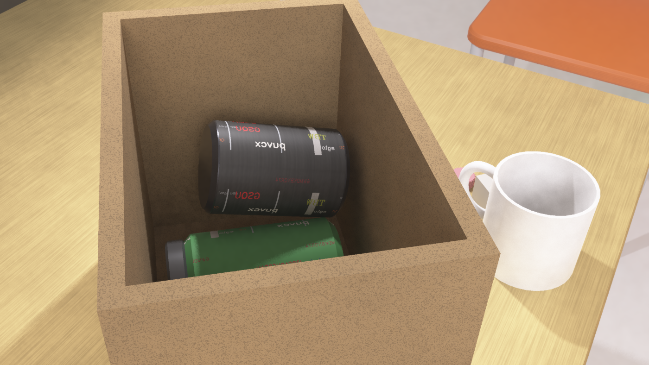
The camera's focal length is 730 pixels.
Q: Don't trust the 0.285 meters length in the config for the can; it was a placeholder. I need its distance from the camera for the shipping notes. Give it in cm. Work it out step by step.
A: Actual span ≈ 12.1 cm
Endpoints: (198, 166), (349, 171)
Span in pixels = √((349 − 198)² + (171 − 166)²) = 151 px
Distance from the camera = focal length × actual span ÷ span in pixels = 730 × 12.1 ÷ 151 = 58.5 cm
